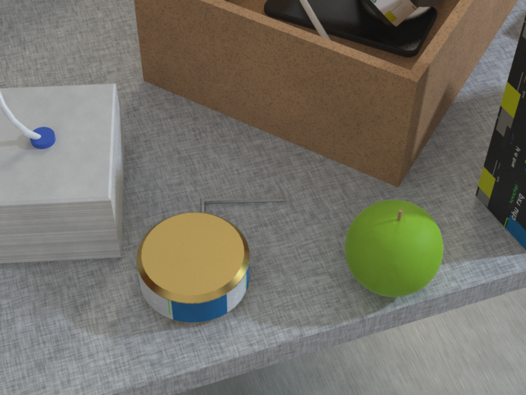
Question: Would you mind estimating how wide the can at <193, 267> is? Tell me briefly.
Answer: The can at <193, 267>: about 0.083 m.

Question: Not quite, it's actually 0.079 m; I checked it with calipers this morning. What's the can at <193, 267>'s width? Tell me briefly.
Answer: 0.079 m wide.

